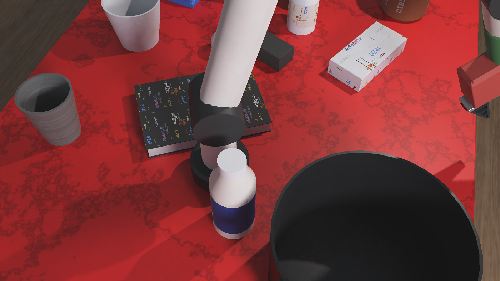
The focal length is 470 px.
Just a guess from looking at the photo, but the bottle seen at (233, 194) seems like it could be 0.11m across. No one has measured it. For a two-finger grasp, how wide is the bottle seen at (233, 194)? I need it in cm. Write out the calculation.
Distance: about 50.2 cm
Edges: (209, 192), (255, 194)
Span in pixels = sqrt((255 - 209)^2 + (194 - 192)^2) = 46 px
Physical span = distance * span in pixels / focal length = 50.2 * 46 / 470 = 4.9 cm
